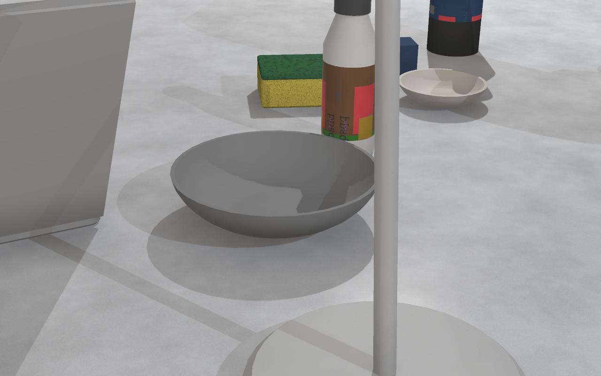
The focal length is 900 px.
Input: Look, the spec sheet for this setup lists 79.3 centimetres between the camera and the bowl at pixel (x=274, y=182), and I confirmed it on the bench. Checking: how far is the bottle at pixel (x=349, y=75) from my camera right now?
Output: Around 82.8 centimetres
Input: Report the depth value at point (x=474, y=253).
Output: Around 69.4 centimetres
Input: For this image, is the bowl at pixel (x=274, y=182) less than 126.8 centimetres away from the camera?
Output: Yes
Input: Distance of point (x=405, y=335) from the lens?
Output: Around 55.7 centimetres
